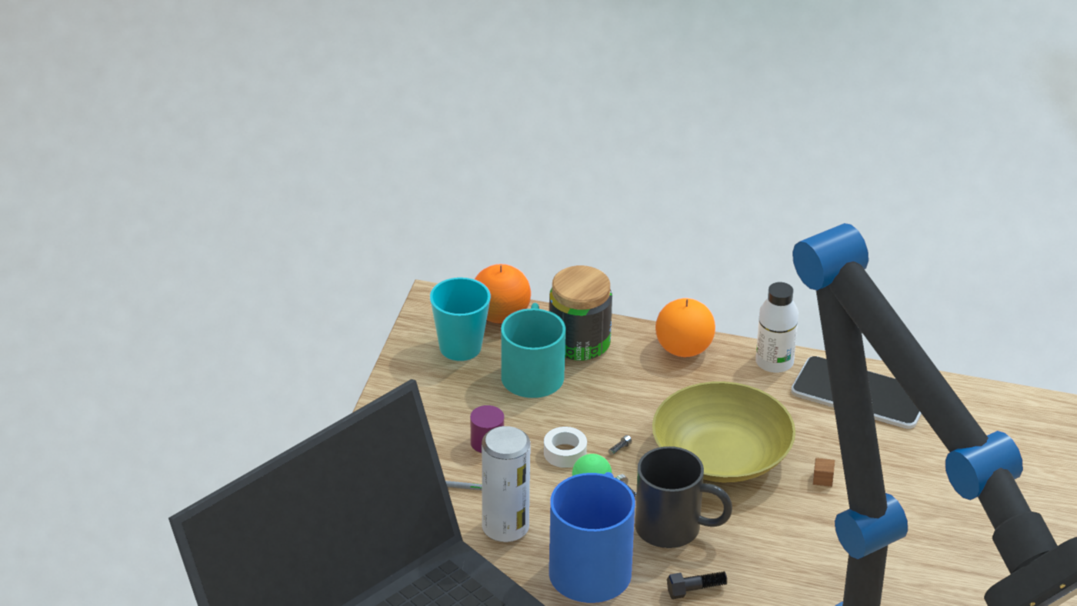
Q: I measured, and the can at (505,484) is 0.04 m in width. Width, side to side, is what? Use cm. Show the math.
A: Physical size = 4.0 cm (as stated)
No estimate is needed, so the answer is 4.0 cm.
